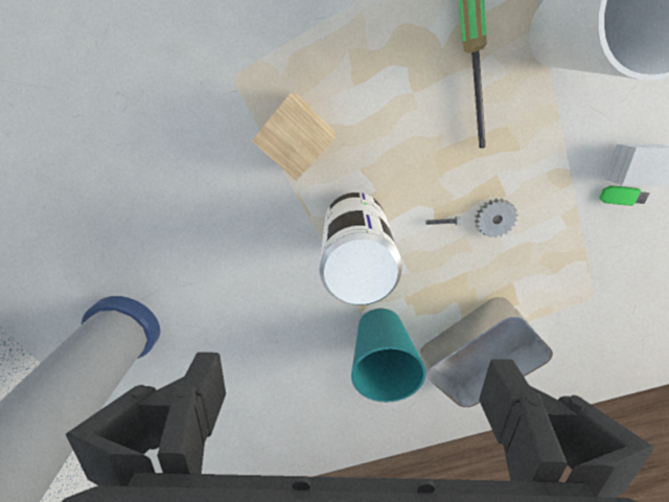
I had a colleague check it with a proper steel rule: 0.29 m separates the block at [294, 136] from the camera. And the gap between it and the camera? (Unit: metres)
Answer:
0.29 m
